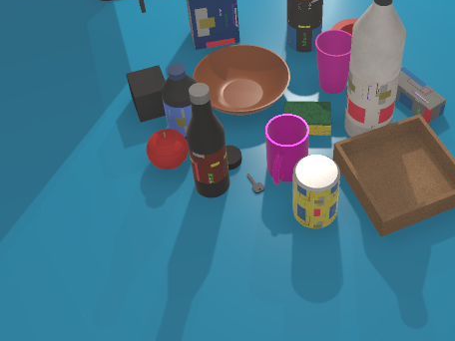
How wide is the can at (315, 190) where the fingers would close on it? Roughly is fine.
7 cm
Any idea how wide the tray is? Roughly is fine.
18 cm
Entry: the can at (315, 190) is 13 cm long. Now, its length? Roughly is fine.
13 cm
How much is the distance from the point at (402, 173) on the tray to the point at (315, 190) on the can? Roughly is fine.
23 cm
